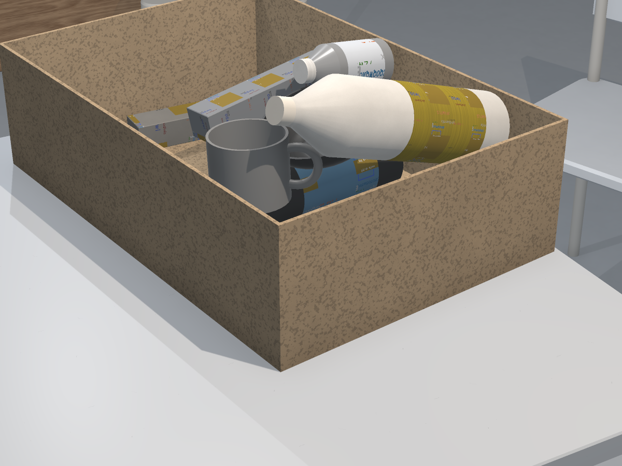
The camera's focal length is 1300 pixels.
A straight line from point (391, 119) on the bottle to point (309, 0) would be 351.1 centimetres long.
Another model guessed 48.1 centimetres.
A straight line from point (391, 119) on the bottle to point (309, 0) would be 351.1 centimetres long.
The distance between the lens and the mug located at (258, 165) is 136.4 centimetres.
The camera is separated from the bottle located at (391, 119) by 136.3 centimetres.
